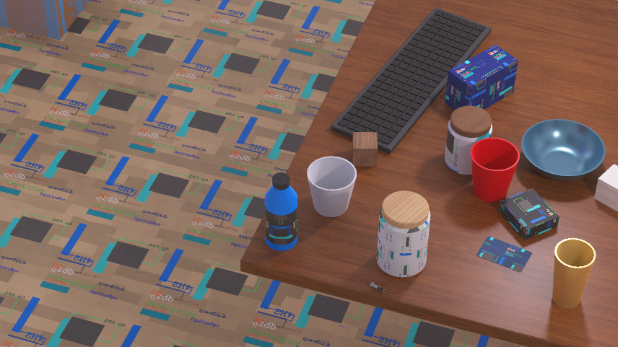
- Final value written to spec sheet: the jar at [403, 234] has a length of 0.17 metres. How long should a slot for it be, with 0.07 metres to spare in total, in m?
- 0.24 metres
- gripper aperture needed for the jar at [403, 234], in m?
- 0.09 metres
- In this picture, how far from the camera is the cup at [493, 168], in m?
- 3.09 metres
